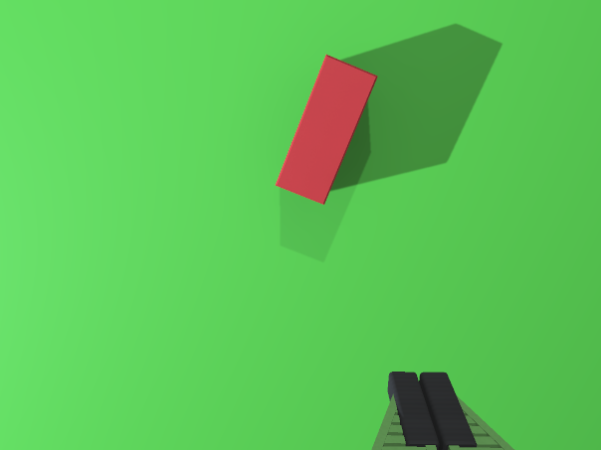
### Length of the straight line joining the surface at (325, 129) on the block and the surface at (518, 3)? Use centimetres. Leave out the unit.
11.4

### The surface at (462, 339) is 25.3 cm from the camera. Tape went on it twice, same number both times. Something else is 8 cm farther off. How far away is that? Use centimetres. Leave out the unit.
33.3

